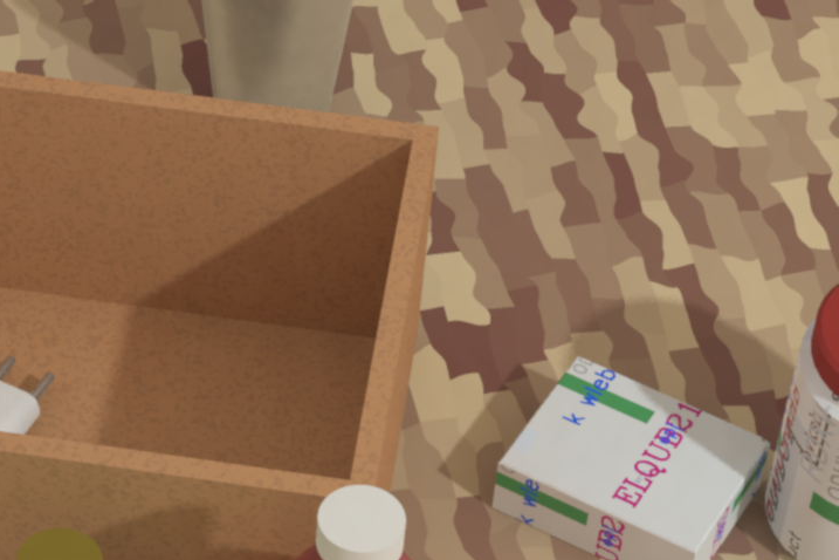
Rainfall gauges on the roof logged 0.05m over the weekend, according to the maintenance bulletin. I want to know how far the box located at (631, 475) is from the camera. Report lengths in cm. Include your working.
Real size: about 9.2 cm
Endpoints: (526, 425), (734, 522)
Apparent size = sqrt((734 - 526)^2 + (522 - 425)^2) = 230 px
Focal length: about 3230 px
Depth = focal length * real size / apparent size = 3230 * 9.2 / 230 = 129.2 cm
